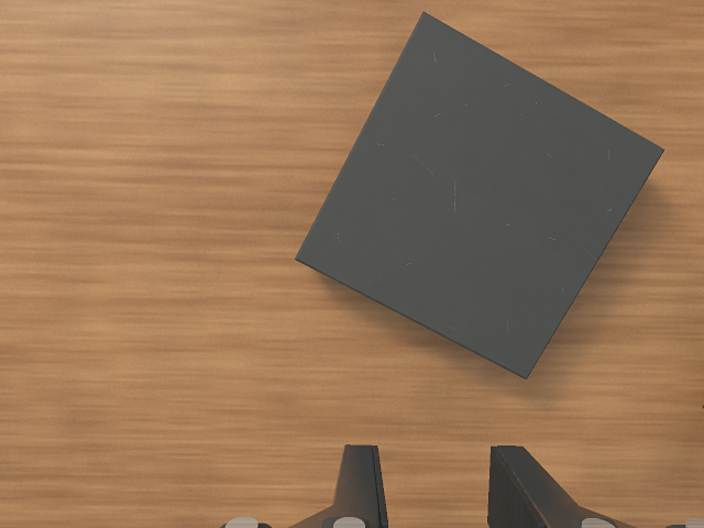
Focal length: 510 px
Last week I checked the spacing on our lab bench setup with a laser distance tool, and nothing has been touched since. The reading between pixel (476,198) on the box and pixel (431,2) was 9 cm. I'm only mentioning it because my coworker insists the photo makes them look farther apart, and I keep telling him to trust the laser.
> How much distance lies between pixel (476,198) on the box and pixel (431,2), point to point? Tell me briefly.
9 cm, as you mentioned.
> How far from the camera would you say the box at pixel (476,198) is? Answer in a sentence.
That's 20.6 cm.
